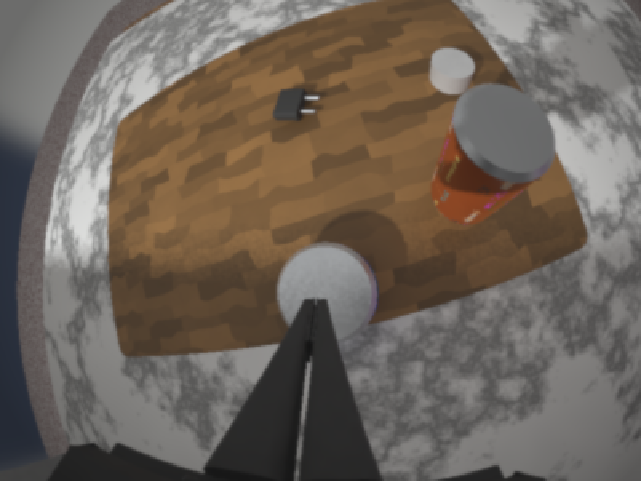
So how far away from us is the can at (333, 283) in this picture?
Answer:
218 millimetres
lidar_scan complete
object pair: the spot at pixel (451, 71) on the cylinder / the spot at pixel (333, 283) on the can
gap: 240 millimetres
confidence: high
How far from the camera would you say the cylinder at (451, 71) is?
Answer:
223 millimetres
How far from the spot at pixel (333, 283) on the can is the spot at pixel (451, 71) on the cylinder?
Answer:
240 millimetres
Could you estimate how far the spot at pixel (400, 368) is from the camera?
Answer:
228 millimetres
